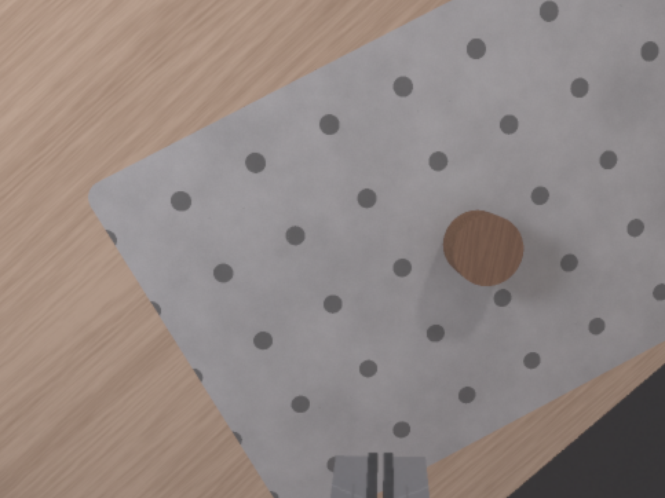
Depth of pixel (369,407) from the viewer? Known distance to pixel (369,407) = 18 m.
It looks closer to 17.6 inches, so I'd double-check that 18 m.
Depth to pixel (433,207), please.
16.6 inches.
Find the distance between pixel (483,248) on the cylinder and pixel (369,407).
5.9 inches.
